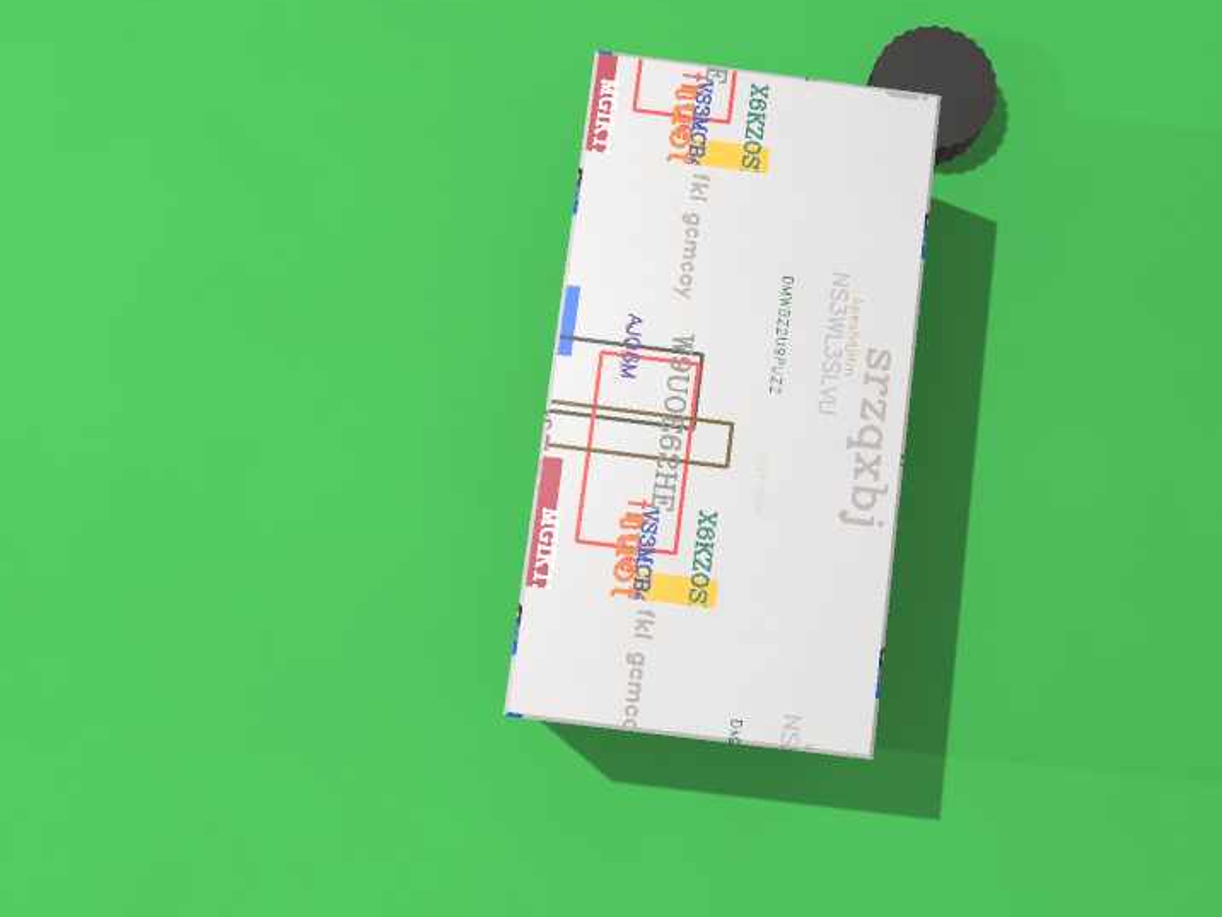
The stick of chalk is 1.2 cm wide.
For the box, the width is 7 cm.
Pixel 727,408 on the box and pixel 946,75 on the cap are 11 cm apart.
